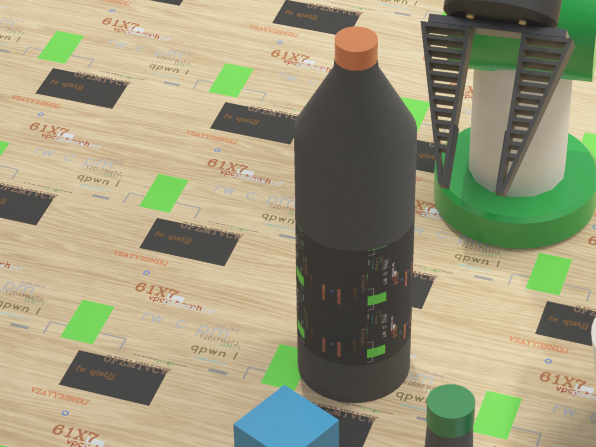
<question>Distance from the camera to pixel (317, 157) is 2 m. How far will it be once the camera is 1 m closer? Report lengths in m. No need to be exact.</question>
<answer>1 m.</answer>
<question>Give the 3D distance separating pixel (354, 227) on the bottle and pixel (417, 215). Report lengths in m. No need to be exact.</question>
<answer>0.4 m.</answer>
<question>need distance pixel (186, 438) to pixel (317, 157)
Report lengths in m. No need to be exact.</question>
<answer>0.3 m.</answer>
